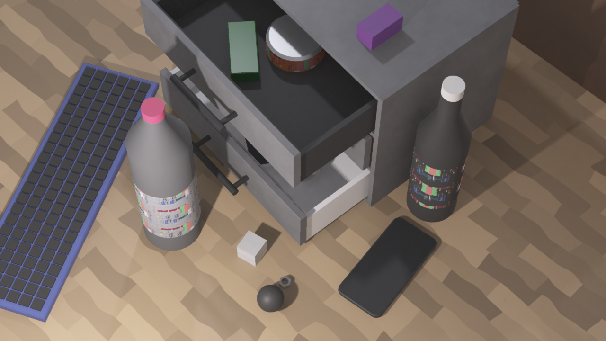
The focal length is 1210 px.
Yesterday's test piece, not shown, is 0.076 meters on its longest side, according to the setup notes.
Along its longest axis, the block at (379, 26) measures 0.06 meters.
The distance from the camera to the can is 1.7 meters.
